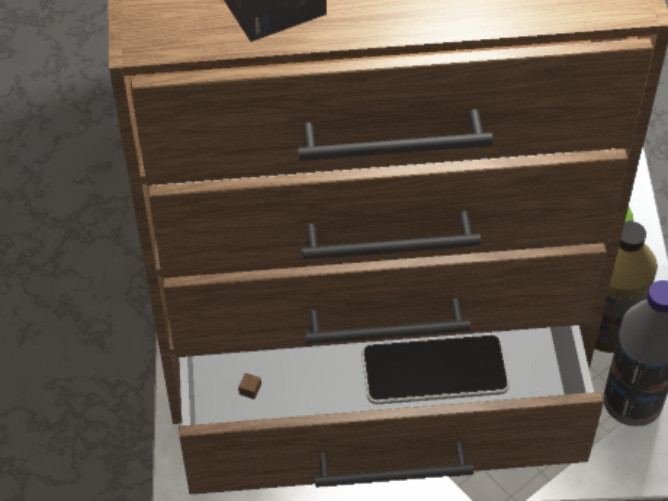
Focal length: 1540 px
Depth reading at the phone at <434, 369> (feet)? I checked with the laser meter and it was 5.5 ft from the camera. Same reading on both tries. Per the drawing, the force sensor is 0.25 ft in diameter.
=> 5.5 ft
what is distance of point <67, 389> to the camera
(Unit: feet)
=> ~9 ft
